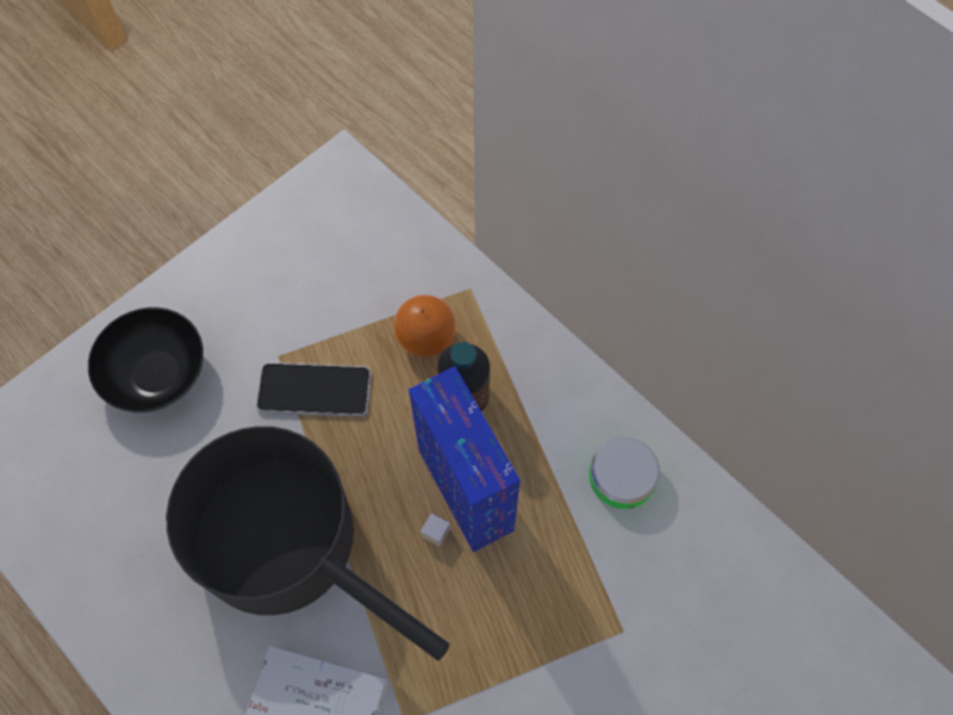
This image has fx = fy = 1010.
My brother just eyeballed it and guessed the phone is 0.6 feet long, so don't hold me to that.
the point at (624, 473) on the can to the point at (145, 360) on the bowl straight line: 2.1 feet.
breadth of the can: 0.3 feet.
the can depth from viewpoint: 4 feet.
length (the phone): 0.5 feet.
